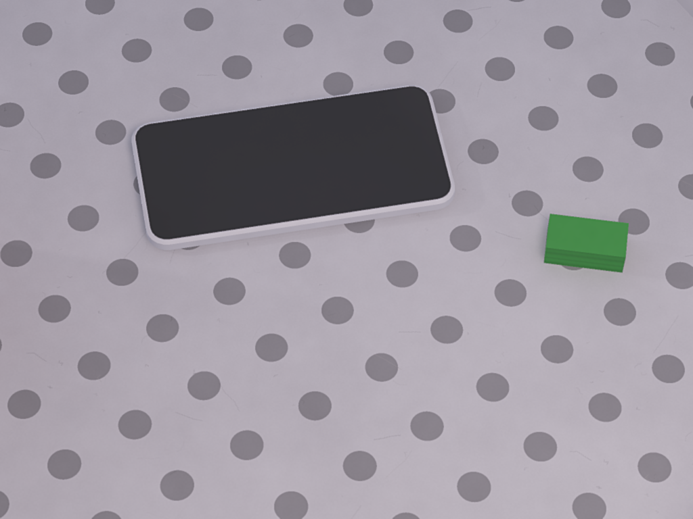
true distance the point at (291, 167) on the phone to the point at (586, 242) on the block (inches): 6
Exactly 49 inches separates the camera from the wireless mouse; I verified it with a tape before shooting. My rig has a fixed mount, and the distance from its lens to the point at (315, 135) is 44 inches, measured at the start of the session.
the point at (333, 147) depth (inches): 44
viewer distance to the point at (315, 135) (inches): 44
